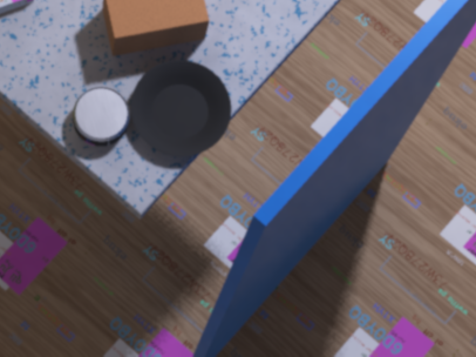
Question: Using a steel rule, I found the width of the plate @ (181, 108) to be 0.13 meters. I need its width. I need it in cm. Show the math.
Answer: Physical span: about 13.0 cm, as given
No estimate is needed, so the answer is 13.0 cm.
